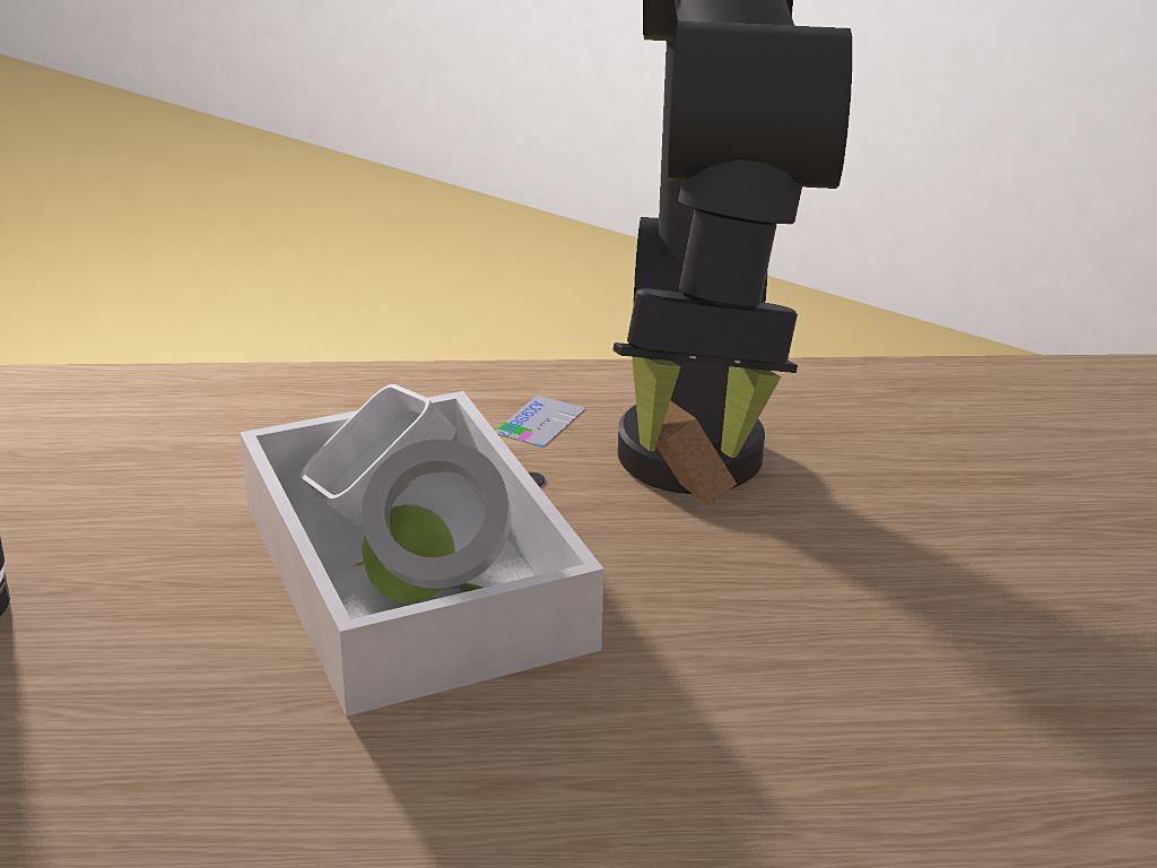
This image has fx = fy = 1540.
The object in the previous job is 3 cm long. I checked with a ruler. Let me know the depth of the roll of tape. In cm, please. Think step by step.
Actual size ≈ 11.0 cm
Edges: (370, 546), (503, 480)
Size in the image = √((503 - 370)² + (546 - 480)²) = 148 px
Depth = focal length · actual size / size in the image = 1540 · 11.0 / 148 = 114.5 cm
